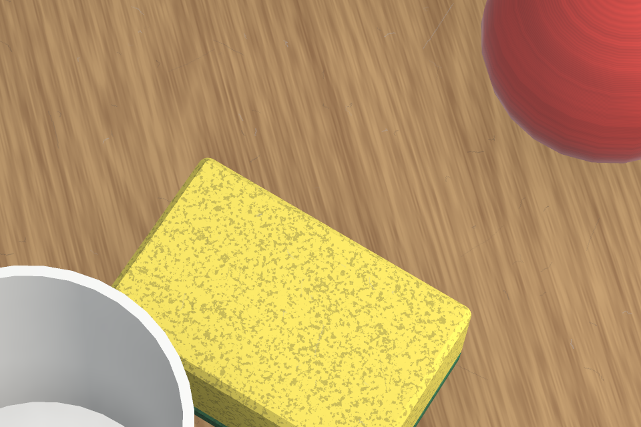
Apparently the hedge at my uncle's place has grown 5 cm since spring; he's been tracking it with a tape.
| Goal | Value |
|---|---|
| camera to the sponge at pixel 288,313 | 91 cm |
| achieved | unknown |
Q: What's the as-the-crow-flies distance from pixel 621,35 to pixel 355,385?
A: 13 cm
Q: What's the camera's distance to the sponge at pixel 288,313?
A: 78 cm
